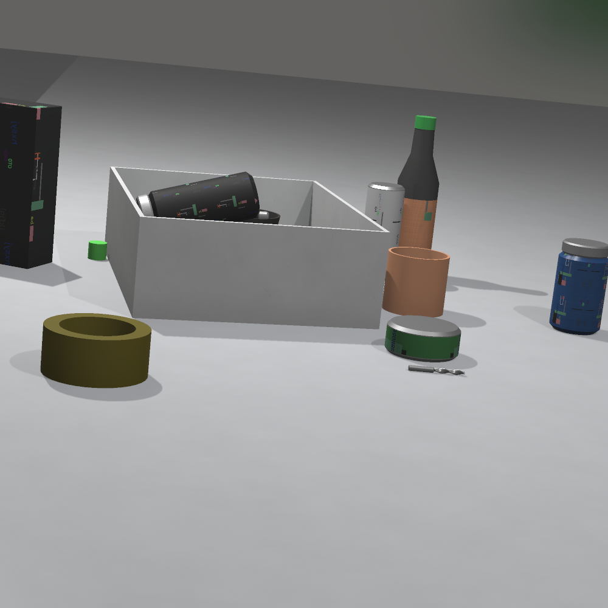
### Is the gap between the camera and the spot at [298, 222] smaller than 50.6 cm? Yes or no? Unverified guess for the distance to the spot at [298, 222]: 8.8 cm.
No

